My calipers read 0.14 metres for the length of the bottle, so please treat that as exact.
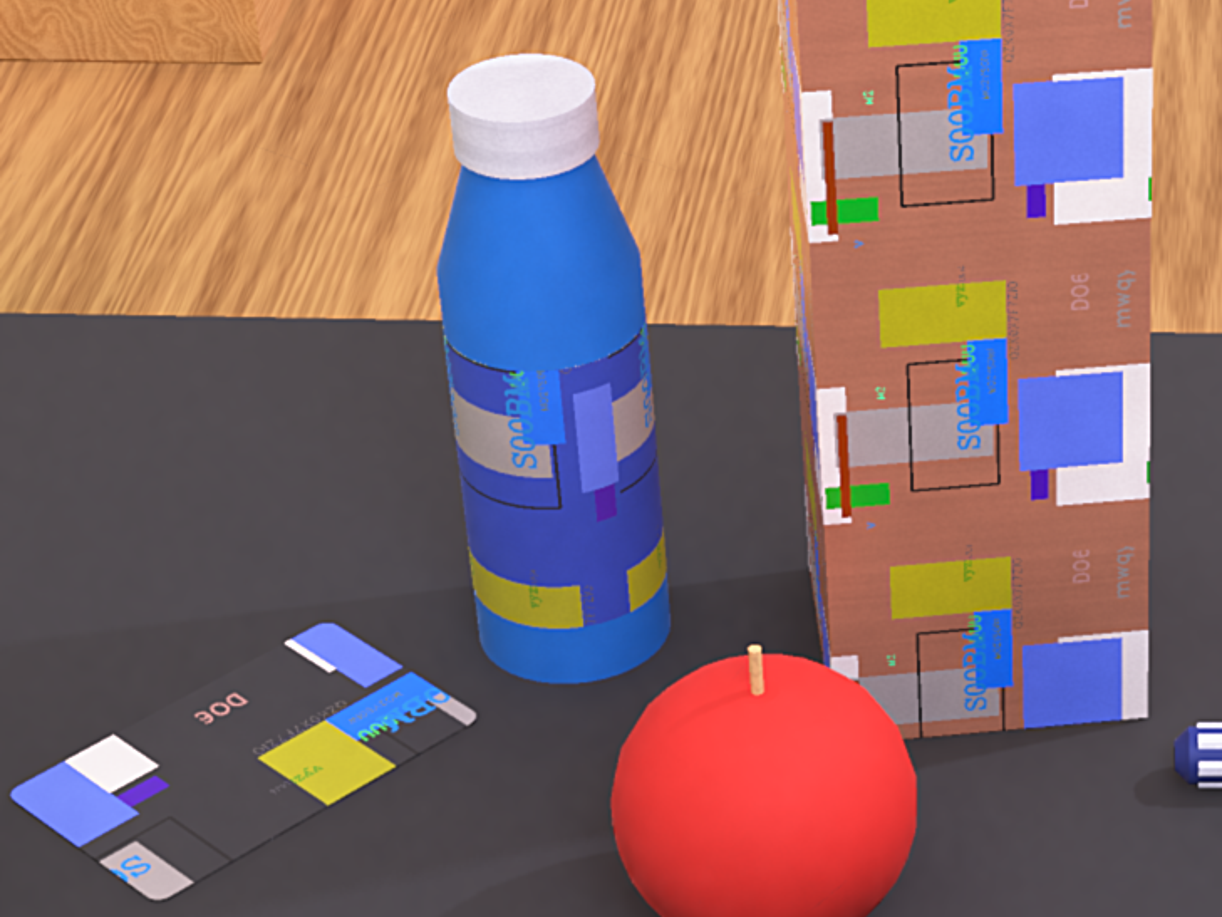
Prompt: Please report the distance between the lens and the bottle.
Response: About 0.785 metres

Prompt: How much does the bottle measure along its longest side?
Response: 0.14 metres

